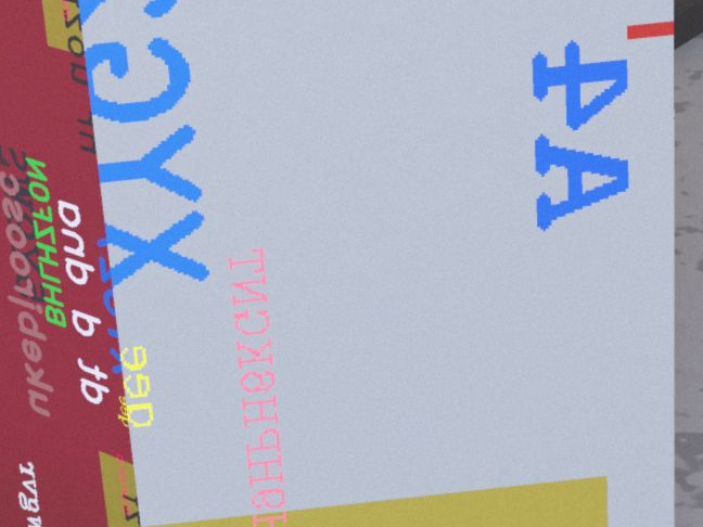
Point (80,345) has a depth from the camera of 45 cm.
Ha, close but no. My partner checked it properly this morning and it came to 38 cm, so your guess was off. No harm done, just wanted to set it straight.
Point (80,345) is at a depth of 38 cm.
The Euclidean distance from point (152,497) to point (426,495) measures 3 cm.
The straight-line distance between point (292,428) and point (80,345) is 13 cm.
